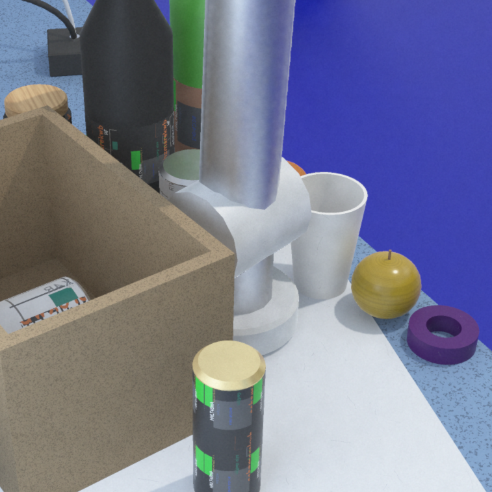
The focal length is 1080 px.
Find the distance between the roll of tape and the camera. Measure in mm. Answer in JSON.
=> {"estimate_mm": 962}
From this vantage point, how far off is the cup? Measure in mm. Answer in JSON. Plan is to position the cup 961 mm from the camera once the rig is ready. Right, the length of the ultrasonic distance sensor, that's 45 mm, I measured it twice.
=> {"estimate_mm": 997}
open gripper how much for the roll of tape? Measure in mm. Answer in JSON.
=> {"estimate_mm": 62}
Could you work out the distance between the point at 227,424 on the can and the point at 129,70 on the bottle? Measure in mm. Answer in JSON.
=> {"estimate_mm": 367}
